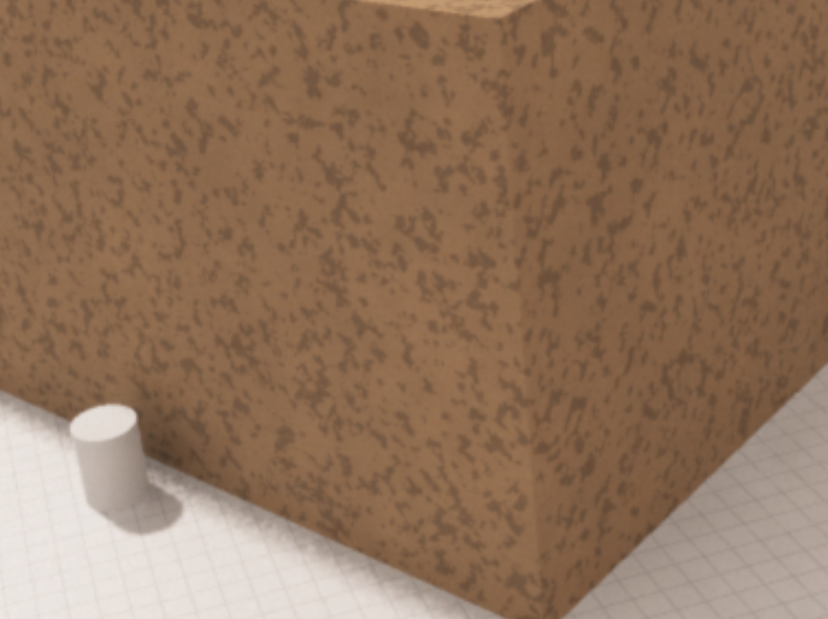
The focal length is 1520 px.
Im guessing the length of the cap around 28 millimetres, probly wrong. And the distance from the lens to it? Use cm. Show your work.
True size ~ 3.3 cm
Opposite edges: (100, 406), (120, 510)
Apparent size = sqrt((120 - 100)**2 + (510 - 406)**2) = 106 px
Distance = focal length * true size / apparent size = 1520 * 3.3 / 106 = 47.3 cm
